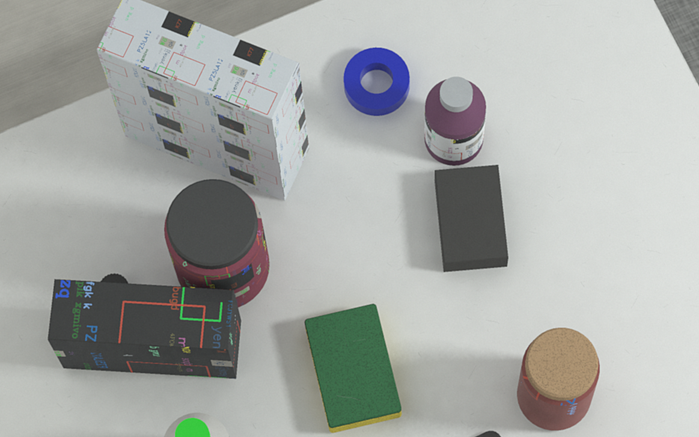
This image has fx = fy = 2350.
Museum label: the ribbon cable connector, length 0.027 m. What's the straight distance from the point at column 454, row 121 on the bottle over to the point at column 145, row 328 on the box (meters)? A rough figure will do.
0.3

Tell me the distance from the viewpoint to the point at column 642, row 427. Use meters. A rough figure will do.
2.2

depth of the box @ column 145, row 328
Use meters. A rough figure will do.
2.1

